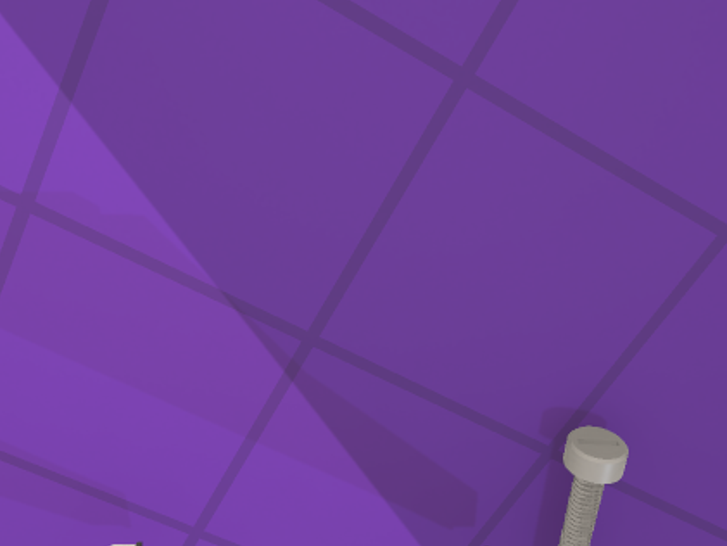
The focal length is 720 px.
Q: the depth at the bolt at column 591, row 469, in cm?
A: 11 centimetres
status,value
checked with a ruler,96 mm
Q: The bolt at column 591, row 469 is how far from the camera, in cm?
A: 9.6 centimetres
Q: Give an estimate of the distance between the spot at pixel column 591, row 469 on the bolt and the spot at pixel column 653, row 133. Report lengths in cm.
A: 4.4 centimetres
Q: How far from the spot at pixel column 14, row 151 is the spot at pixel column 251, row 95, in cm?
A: 2.9 centimetres
